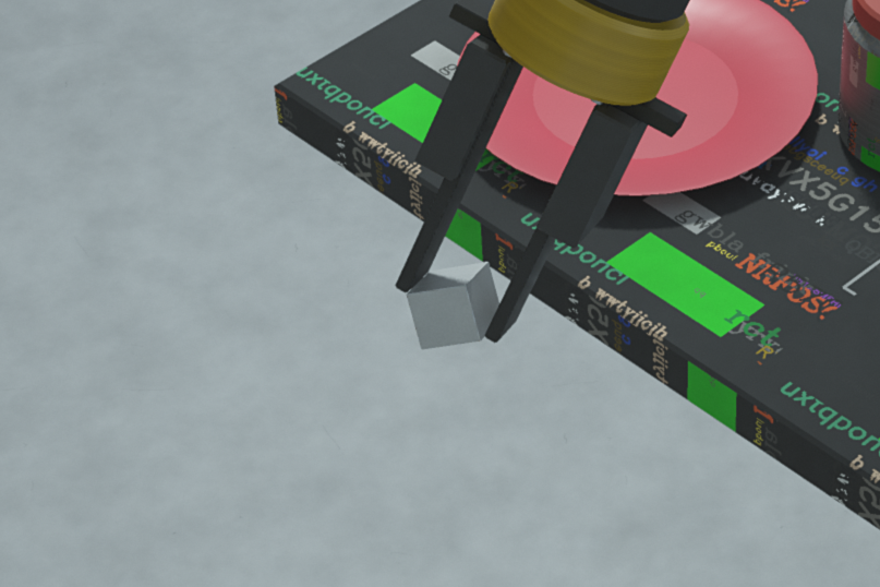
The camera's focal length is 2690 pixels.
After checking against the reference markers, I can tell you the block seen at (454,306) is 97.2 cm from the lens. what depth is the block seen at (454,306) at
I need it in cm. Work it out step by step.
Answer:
Depth ~ 97.2 cm (your figure)
There's nothing to calculate: the depth is 97.2 cm.
